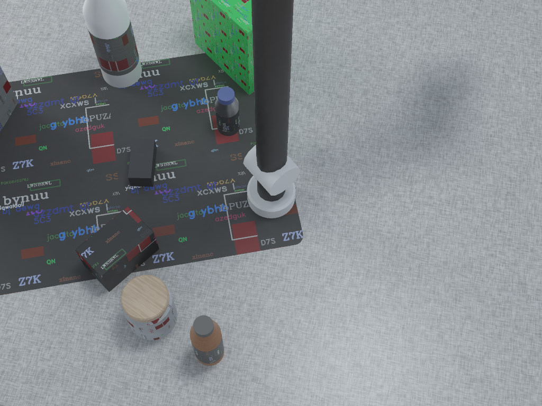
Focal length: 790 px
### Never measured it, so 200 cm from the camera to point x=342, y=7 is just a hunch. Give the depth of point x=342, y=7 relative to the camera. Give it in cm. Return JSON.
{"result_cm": 160}

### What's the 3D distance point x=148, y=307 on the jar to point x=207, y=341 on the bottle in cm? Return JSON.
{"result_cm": 10.9}

